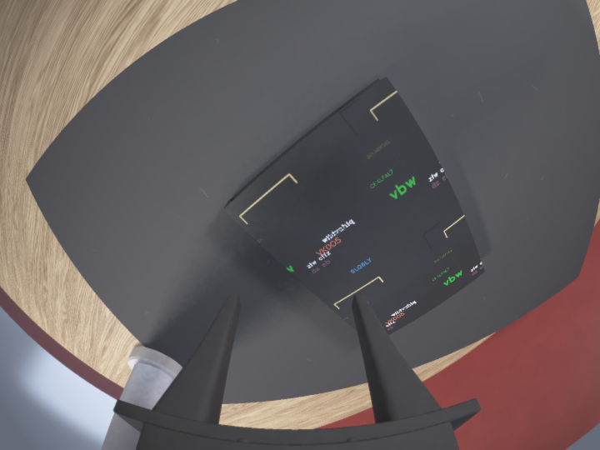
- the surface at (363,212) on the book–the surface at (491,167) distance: 4.9 inches
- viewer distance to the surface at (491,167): 6.6 inches
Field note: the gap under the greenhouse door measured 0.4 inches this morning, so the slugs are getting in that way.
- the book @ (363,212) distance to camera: 6.7 inches
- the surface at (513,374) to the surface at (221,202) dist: 24.6 inches
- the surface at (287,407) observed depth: 13.8 inches
